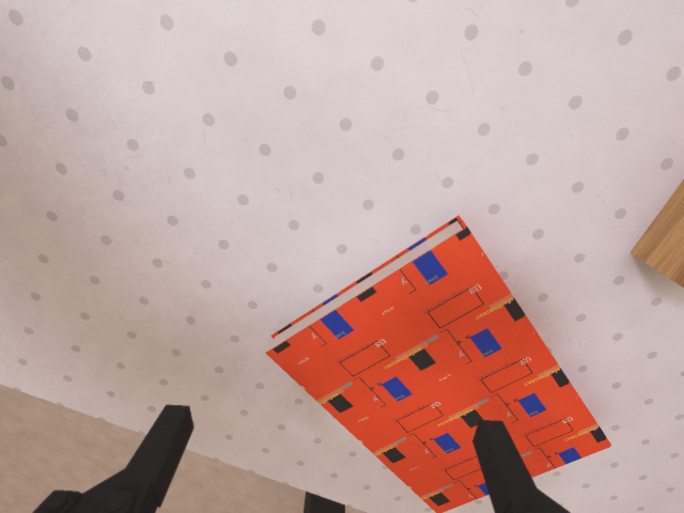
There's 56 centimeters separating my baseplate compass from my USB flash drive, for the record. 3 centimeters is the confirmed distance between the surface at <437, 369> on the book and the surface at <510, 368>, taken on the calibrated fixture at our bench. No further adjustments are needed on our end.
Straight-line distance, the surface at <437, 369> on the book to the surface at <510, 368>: 3 centimeters.
